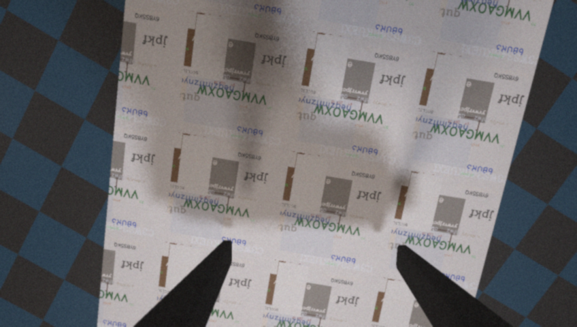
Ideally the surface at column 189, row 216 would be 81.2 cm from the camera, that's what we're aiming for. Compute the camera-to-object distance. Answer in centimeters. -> The z-distance from the camera to the surface at column 189, row 216 is 18.6 cm.
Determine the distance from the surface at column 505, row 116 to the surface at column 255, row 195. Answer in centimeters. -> Measured point to point, the surface at column 505, row 116 and the surface at column 255, row 195 are 13.7 cm apart.
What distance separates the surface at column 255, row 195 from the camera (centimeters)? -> Measured from the camera, the surface at column 255, row 195 is 18.3 cm away.
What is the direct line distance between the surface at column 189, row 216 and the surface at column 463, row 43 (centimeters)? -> Going straight from the surface at column 189, row 216 to the surface at column 463, row 43 covers 16.9 cm.
